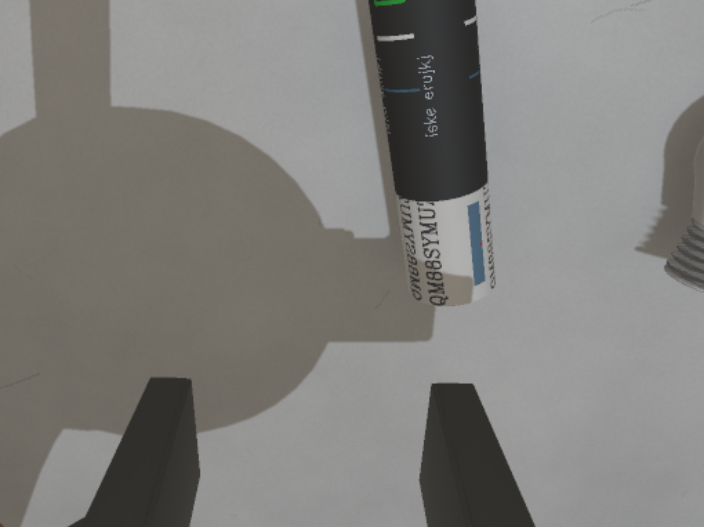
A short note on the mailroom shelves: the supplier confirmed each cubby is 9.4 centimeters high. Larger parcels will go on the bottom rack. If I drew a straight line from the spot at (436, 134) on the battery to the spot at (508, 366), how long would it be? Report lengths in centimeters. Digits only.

8.1

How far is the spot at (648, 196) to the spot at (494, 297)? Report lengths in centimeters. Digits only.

4.4

